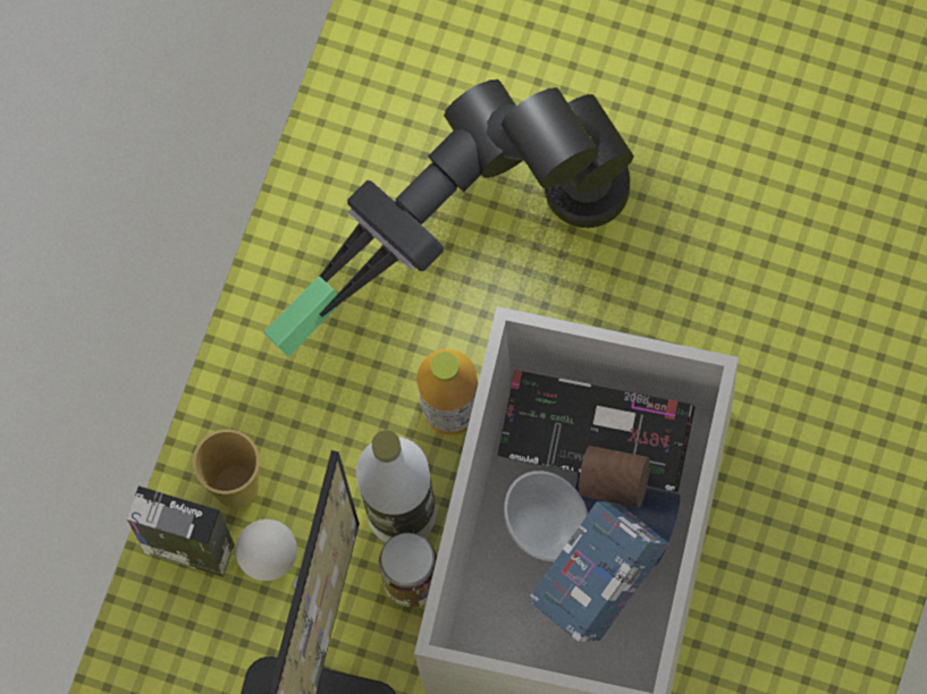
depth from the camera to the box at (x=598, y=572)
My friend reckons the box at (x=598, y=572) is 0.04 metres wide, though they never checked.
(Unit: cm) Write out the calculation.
Real span ≈ 8.8 cm
Edges: (564, 547), (631, 595)
Span in pixels = √((631 − 564)² + (595 − 547)²) = 82 px
Focal length ≈ 3730 px
Distance = focal length × real span ÷ span in pixels = 3730 × 8.8 ÷ 82 = 400.3 cm
